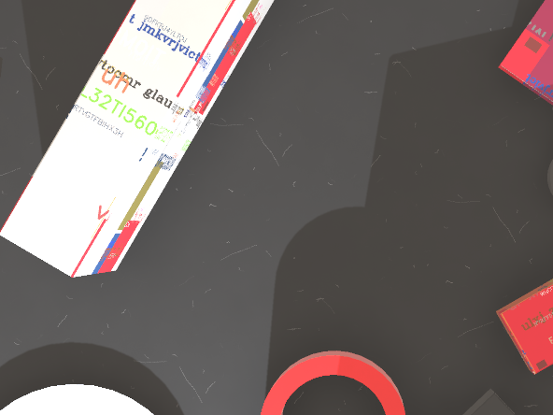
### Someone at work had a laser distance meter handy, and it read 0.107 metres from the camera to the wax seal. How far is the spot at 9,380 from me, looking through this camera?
~1.293 metres

